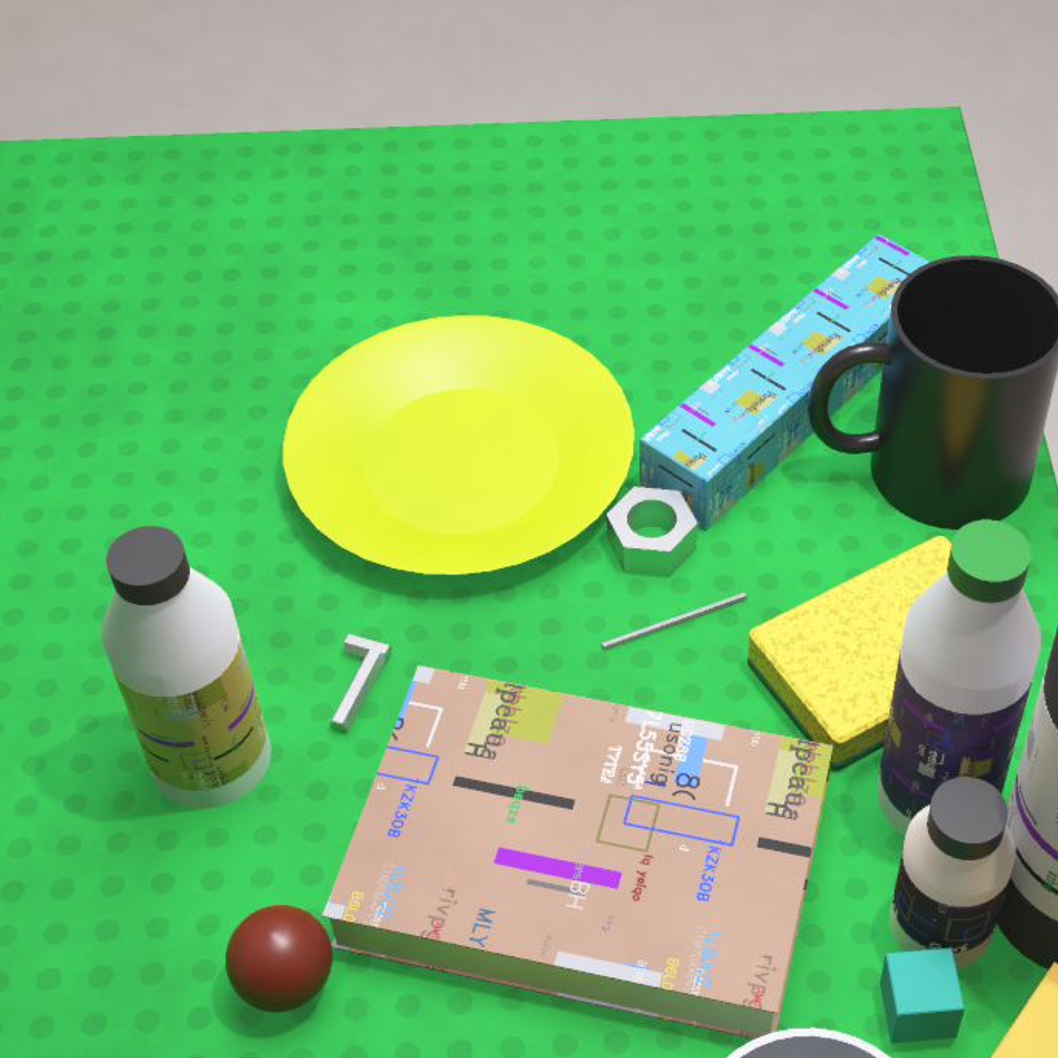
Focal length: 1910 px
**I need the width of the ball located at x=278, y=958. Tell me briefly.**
Measured across, the ball located at x=278, y=958 comes to 42 mm.

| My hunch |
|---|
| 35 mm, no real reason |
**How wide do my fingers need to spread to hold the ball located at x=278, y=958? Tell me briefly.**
The physical width of the ball located at x=278, y=958 comes out to 42 mm.

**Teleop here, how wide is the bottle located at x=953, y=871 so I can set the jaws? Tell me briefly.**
In reality, the bottle located at x=953, y=871 is 42 mm wide.

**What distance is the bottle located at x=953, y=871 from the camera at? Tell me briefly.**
The distance between the lens and the bottle located at x=953, y=871 is 744 mm.

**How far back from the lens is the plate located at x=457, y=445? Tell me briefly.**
The plate located at x=457, y=445 sits 974 mm from the camera.

